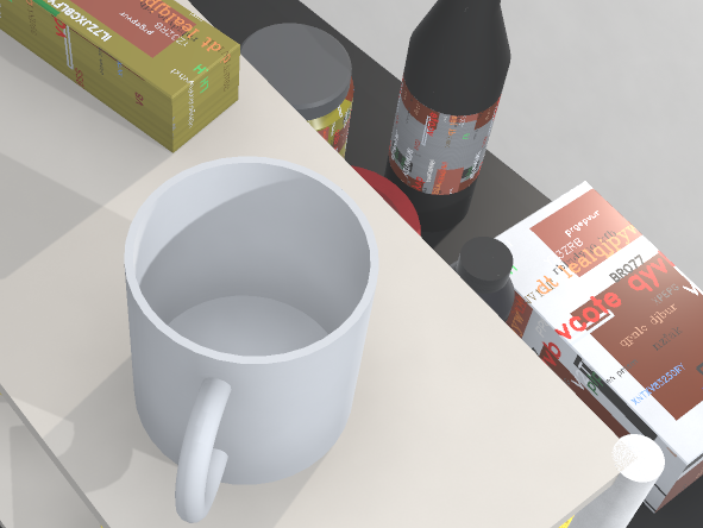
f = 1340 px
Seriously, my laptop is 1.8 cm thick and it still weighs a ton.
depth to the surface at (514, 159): 132.6 cm.
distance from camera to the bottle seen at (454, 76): 76.1 cm.
